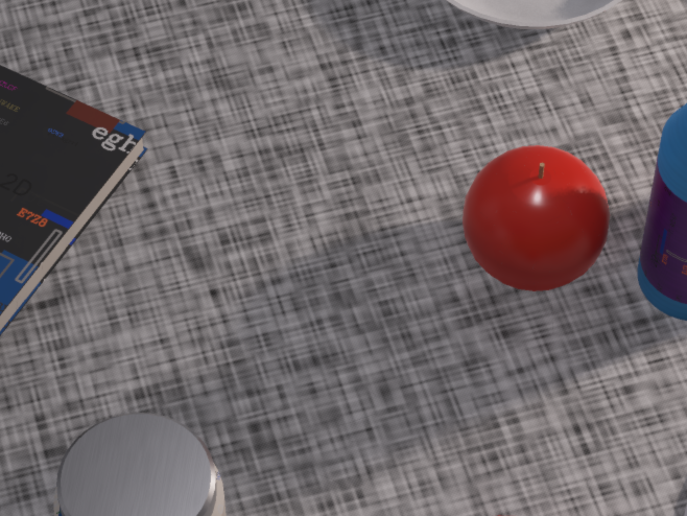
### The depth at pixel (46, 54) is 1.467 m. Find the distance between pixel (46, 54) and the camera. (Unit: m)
1.467 m

